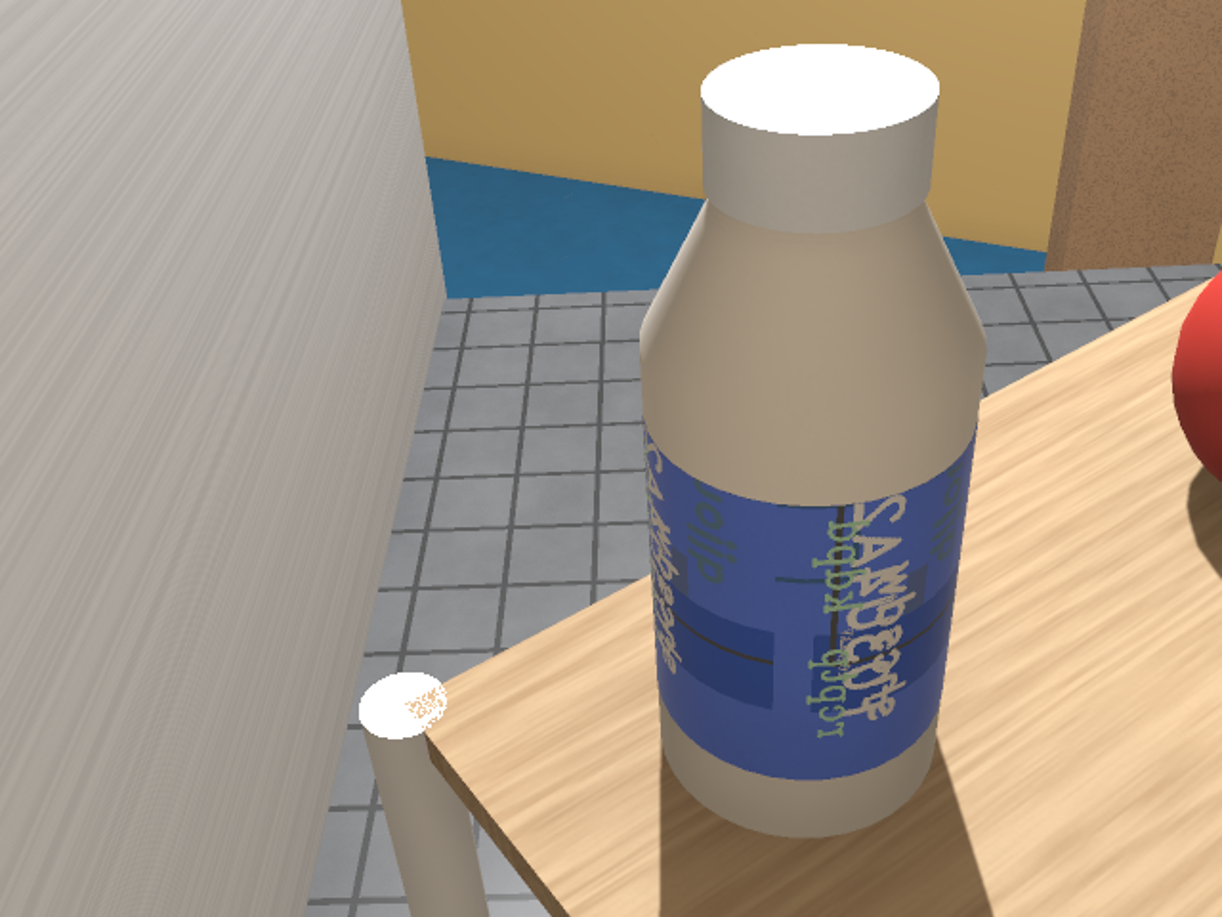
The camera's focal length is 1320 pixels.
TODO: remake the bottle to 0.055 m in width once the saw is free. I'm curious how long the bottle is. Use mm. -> Approx. 126mm.
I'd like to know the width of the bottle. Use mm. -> Approx. 47mm.
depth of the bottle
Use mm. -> Approx. 171mm.
